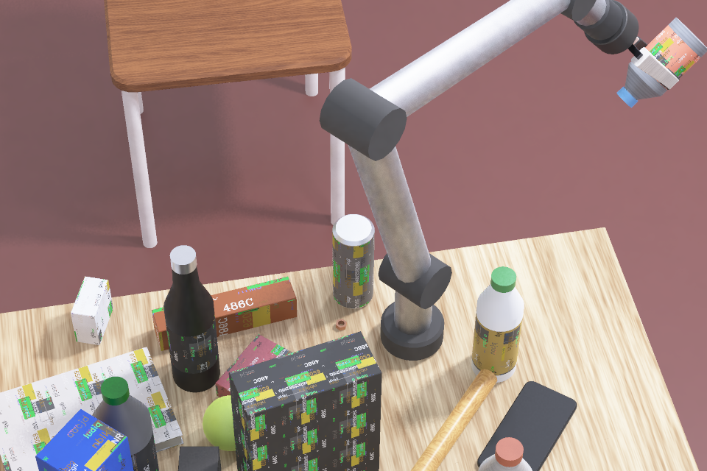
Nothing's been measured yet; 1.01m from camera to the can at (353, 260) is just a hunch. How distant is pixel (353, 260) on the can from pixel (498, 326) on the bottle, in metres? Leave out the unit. 0.21
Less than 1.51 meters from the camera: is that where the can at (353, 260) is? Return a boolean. false
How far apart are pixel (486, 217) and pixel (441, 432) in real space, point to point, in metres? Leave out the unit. 1.38
